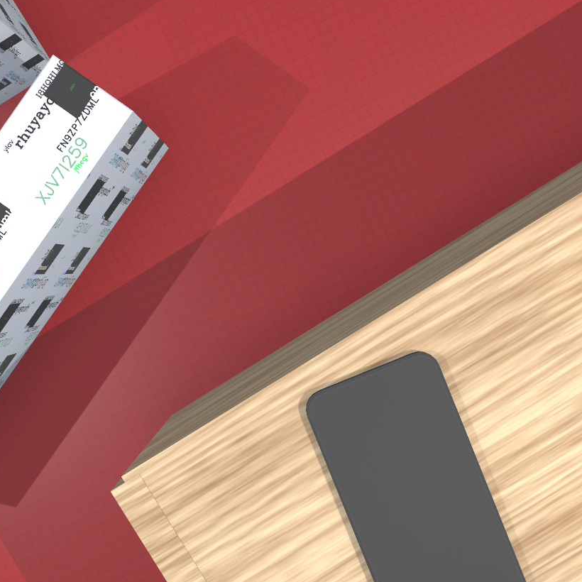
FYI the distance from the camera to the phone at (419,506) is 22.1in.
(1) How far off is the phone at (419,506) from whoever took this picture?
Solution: 22.1in
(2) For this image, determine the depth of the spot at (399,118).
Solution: 31.9in
